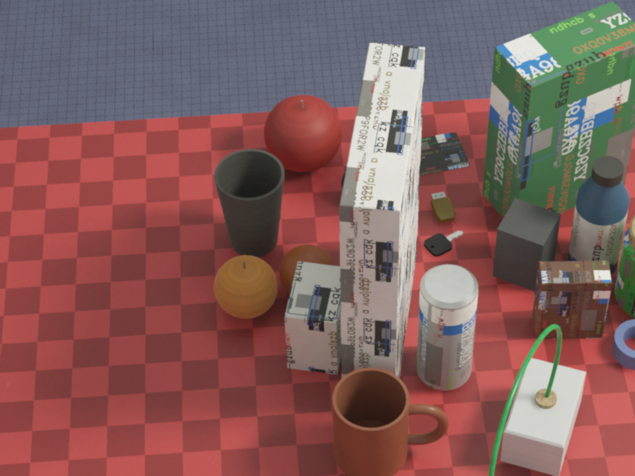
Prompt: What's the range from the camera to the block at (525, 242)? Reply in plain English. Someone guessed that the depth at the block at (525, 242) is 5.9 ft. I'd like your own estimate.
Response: 5.3 ft or so.

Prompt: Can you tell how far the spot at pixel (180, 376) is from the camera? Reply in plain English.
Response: Somewhere near 5.2 ft.

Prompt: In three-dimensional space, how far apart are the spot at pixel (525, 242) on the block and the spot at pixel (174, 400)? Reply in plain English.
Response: Around 1.2 ft, point to point.

